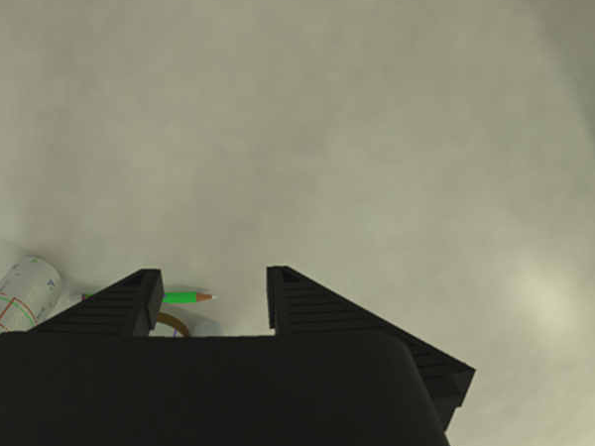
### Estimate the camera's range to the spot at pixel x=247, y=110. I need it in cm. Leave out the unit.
29.8

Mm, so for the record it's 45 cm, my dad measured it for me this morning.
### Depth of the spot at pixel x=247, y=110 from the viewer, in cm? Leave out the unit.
45

